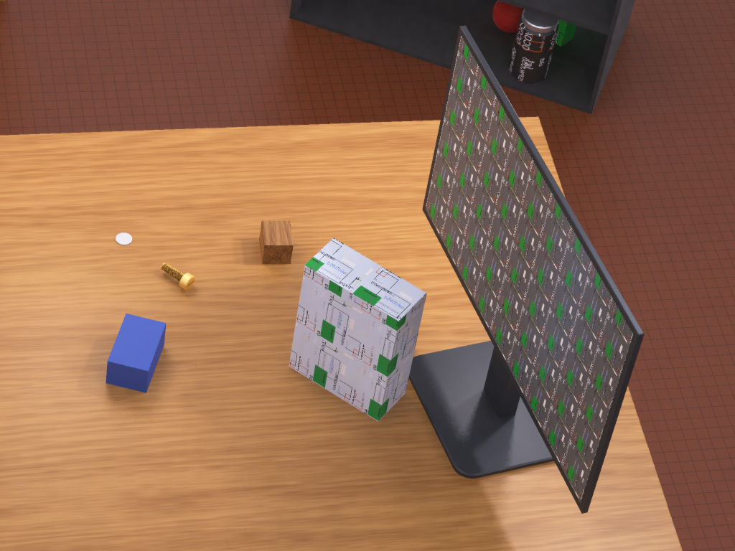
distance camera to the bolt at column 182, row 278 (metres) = 3.4
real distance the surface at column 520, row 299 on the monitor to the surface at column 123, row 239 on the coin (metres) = 0.6
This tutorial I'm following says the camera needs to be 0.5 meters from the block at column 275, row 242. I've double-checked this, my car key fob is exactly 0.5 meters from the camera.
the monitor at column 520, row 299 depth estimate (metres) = 3.1
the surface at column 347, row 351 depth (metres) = 3.2
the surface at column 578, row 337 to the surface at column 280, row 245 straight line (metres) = 0.6
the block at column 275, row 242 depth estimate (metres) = 3.4
